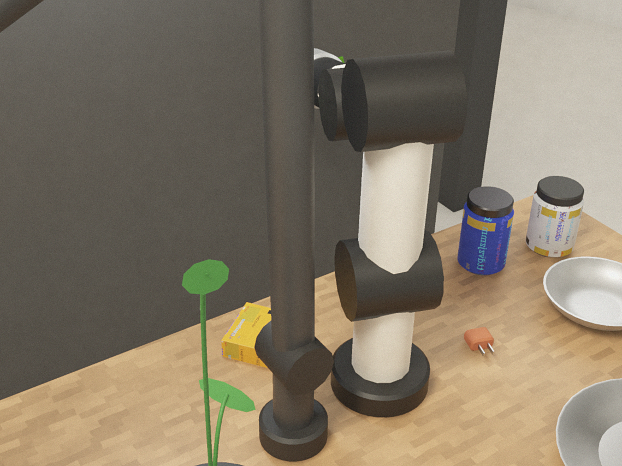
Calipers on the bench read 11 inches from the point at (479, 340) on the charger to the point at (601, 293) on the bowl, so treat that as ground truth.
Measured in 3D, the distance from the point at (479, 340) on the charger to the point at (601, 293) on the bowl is 11 inches.
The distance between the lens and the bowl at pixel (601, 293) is 60.9 inches.
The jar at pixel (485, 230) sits 60.3 inches from the camera.
